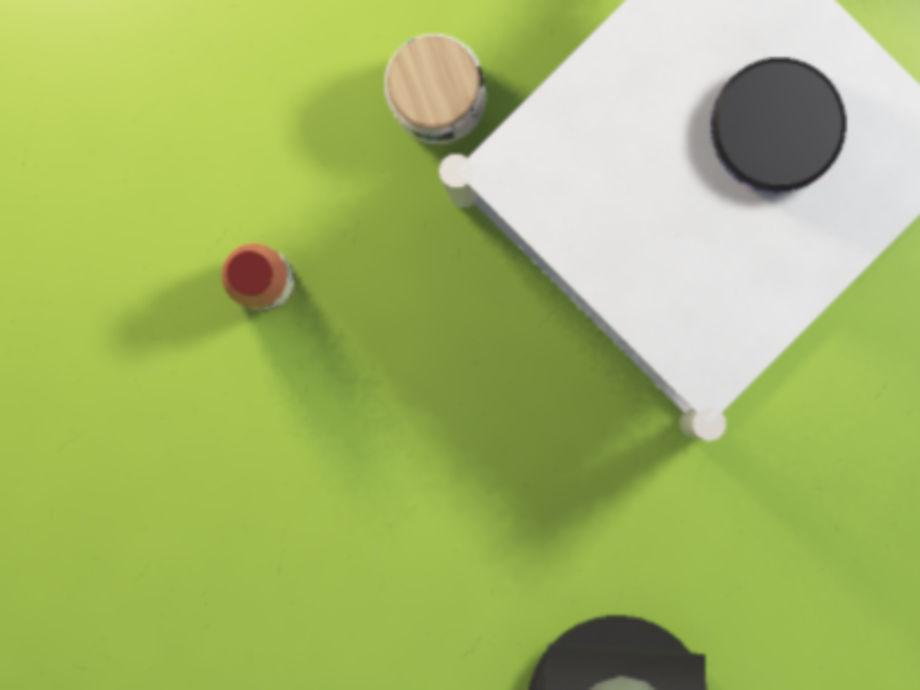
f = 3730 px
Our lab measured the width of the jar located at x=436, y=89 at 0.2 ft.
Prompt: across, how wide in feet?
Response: 0.2 ft

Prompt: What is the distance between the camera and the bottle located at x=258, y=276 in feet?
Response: 7.6 ft

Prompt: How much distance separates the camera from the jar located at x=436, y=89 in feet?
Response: 7.6 ft

